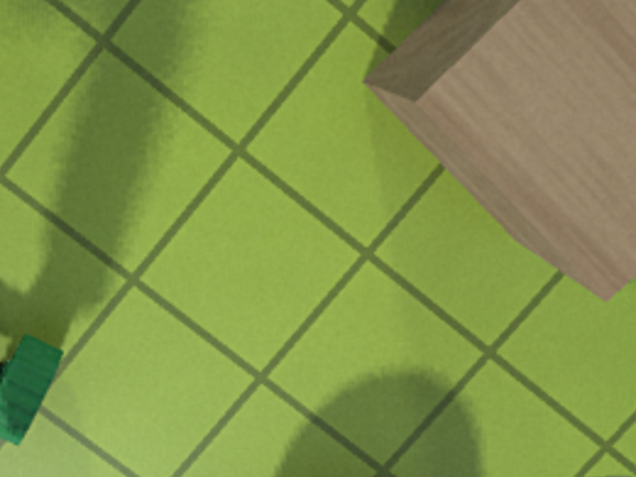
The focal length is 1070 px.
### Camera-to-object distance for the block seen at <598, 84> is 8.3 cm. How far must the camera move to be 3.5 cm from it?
4.8 cm

